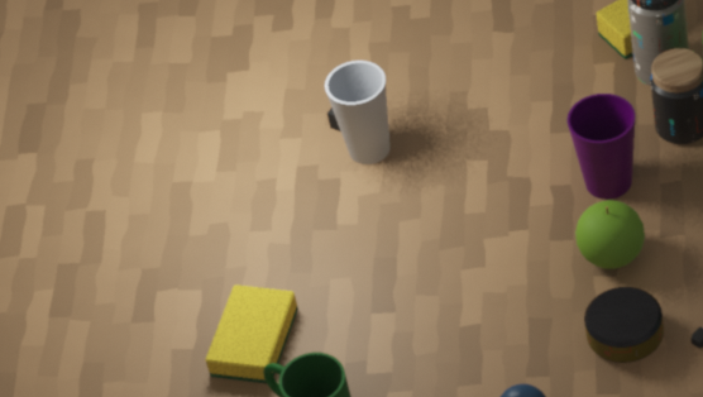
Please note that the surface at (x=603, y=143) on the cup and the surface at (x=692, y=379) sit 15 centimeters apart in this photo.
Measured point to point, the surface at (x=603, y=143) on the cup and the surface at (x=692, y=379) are 15 centimeters apart.
